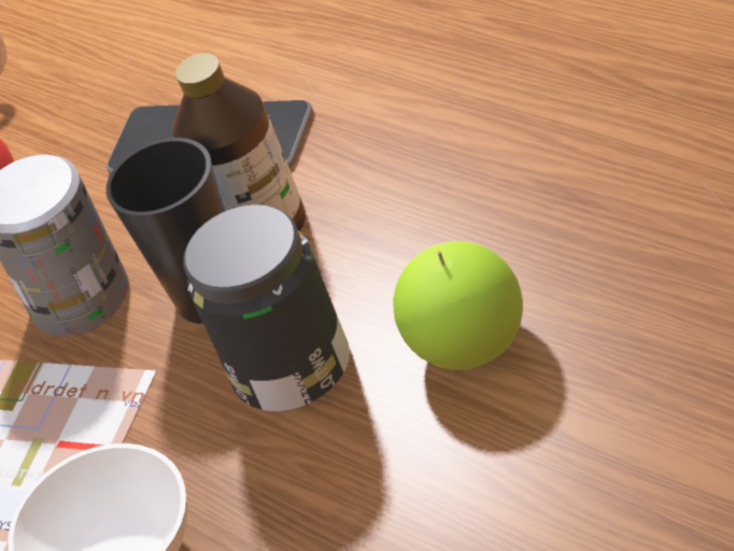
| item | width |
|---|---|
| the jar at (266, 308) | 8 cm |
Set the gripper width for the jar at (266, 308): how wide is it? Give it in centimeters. 8
